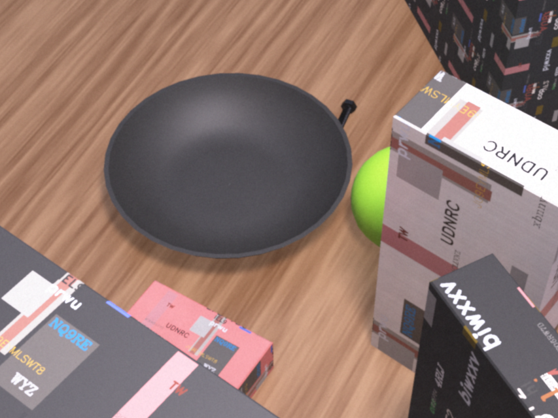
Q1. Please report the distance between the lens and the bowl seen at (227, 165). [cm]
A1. 76.9

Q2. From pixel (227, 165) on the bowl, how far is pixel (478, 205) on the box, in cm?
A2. 26.8

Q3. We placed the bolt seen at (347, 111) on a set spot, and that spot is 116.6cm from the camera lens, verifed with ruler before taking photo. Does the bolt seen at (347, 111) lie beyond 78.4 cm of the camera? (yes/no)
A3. Yes

